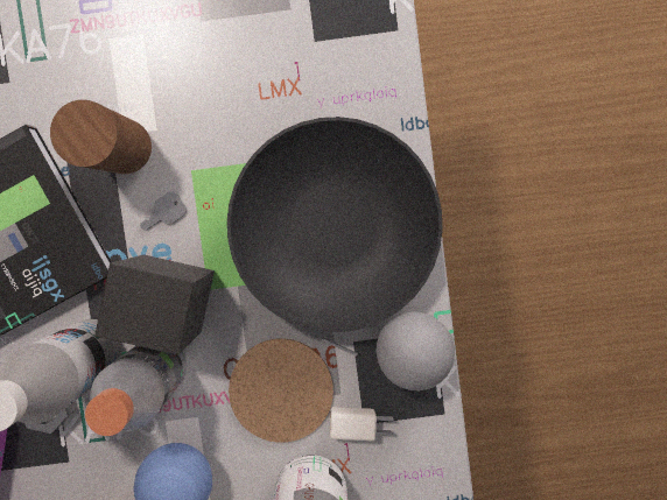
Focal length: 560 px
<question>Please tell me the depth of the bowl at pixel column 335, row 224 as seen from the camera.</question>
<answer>About 511 mm.</answer>
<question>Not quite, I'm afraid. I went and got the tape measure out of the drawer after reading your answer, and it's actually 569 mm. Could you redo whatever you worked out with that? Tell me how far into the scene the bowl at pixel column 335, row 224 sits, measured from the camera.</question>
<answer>569 mm.</answer>
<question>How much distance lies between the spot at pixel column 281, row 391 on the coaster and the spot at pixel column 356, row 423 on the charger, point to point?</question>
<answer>About 82 mm.</answer>
